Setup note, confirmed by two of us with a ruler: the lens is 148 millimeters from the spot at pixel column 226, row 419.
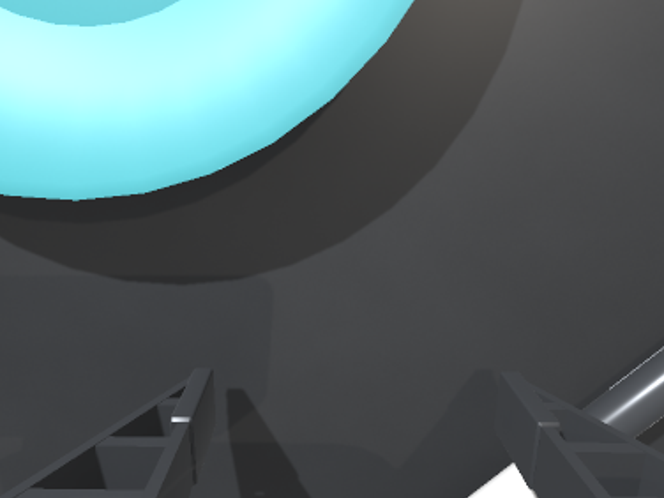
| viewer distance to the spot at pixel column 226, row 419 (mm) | 148 |
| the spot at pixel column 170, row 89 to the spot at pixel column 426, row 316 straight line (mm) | 100 |
